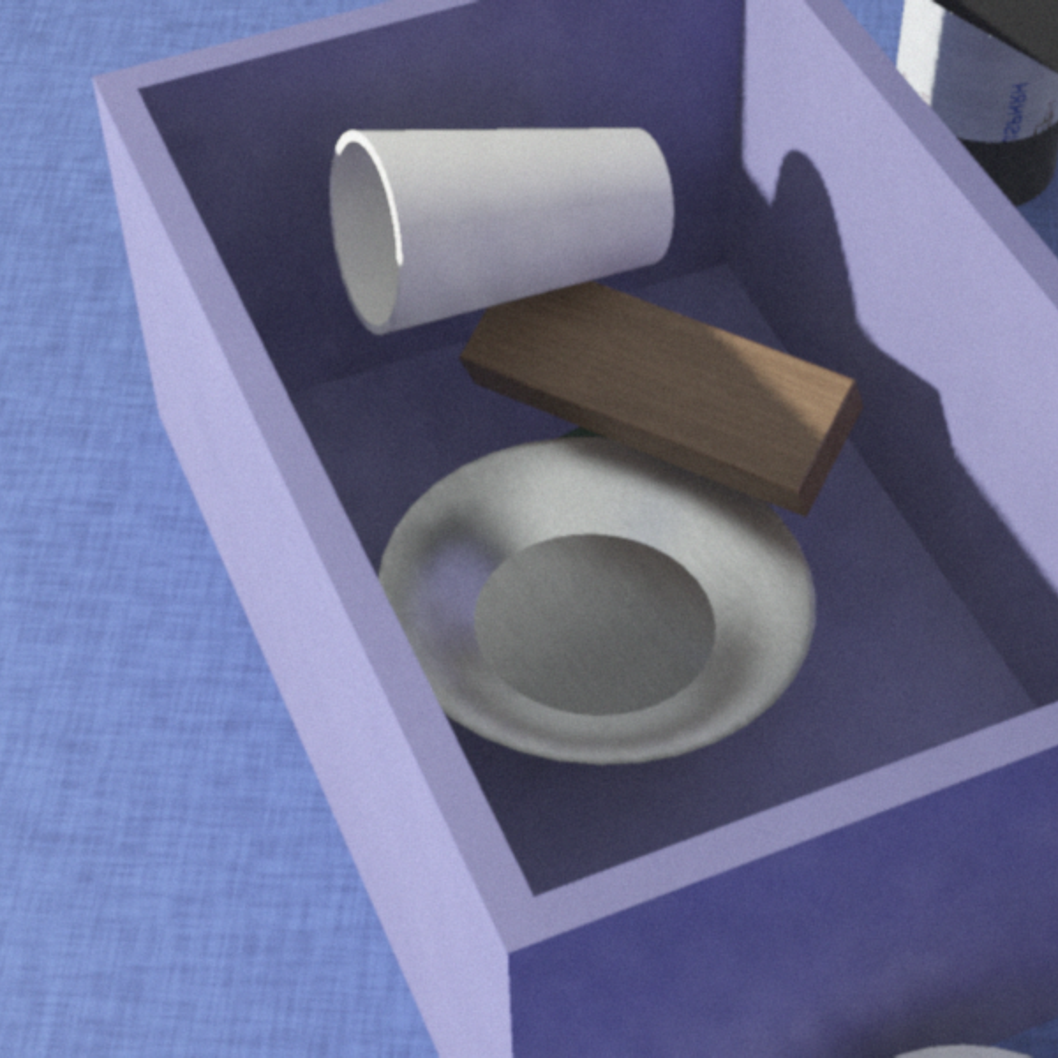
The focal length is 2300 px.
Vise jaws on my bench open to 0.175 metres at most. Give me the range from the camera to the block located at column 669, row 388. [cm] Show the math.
True size: about 14.2 cm
Edges: (487, 310), (839, 452)
Apparent size = sqrt((839 - 487)^2 + (452 - 310)^2) = 380 px
Depth = focal length * true size / apparent size = 2300 * 14.2 / 380 = 85.9 cm
